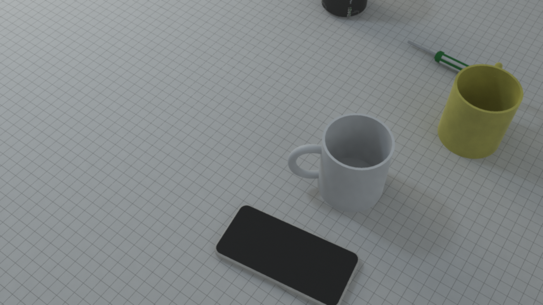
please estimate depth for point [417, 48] 85.3 centimeters
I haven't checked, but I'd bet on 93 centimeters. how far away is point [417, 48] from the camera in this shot 85.3 centimeters
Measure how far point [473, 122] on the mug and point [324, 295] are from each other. 26.6 centimeters
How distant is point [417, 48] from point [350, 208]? 29.9 centimeters
